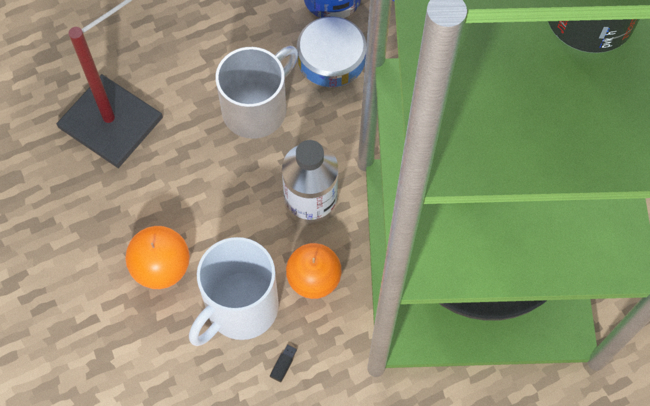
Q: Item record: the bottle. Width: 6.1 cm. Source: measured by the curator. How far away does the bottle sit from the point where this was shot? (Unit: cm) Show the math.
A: True size ≈ 6.1 cm (your figure)
Edge pixels: (283, 182), (337, 182)
Size in the image = 337 - 283 = 54 px
Focal length ≈ 1040 px
Depth = focal length × true size / size in the image = 1040 × 6.1 / 54 = 117.5 cm
